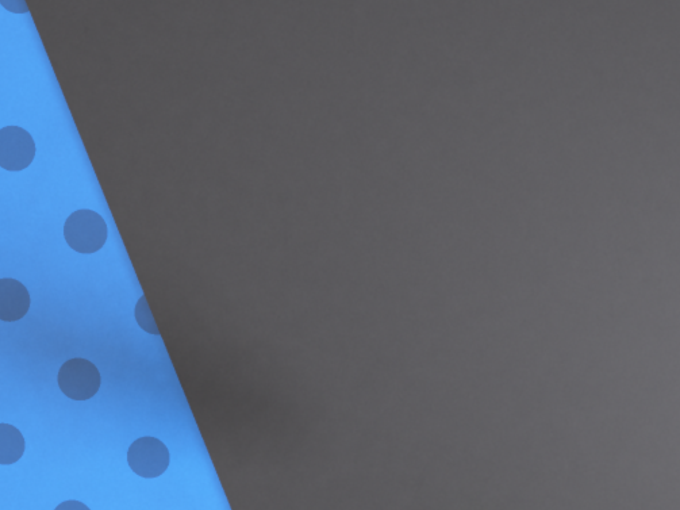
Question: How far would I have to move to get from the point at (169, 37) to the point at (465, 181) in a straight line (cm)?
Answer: My estimate is 8.9 cm.

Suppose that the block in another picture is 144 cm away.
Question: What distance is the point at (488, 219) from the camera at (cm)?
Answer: 19.2 cm, roughly.

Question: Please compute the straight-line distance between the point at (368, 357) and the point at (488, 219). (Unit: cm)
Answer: About 5.1 cm.

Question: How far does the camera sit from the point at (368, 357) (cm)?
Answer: Approximately 19.6 cm.

